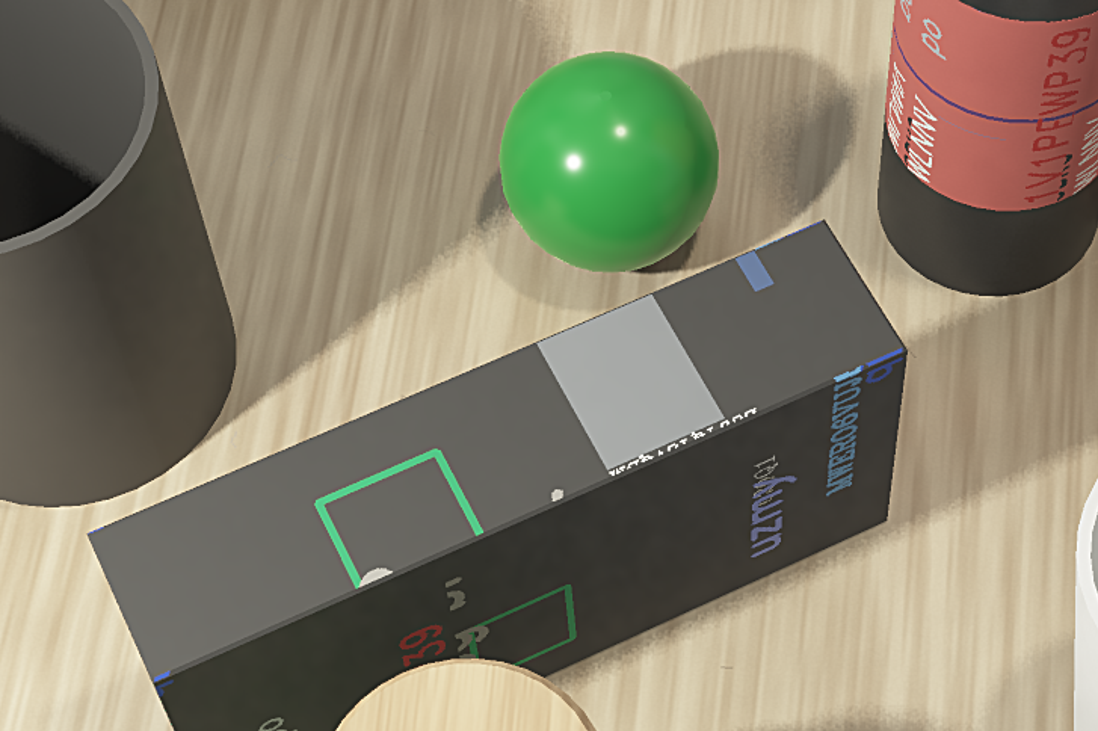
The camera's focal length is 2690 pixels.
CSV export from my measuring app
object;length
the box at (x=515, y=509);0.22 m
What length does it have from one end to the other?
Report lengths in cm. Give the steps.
True size = 22.0 cm (from the question)
No estimate is needed, so the answer is 22.0 cm.
